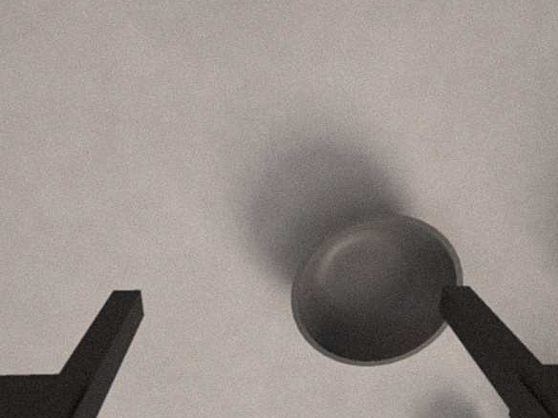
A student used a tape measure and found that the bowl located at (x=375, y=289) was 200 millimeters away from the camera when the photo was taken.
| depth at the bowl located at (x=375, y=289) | 200 millimeters |
